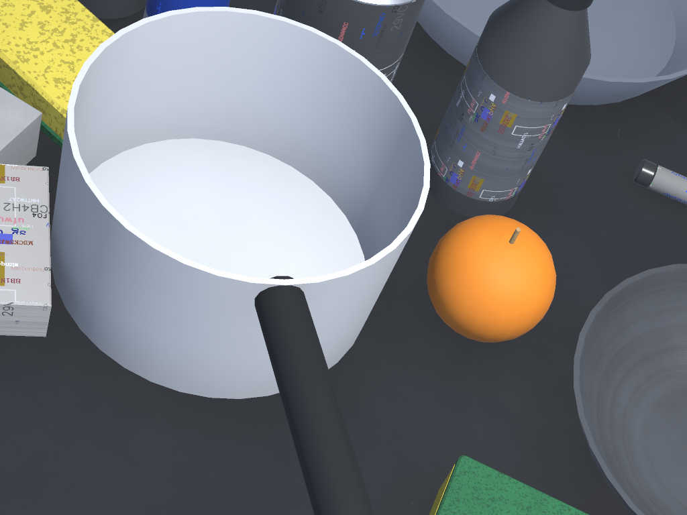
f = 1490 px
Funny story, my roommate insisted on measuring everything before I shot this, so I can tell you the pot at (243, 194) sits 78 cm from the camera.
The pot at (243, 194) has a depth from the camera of 78 cm.
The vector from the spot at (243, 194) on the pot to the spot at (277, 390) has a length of 12 cm.
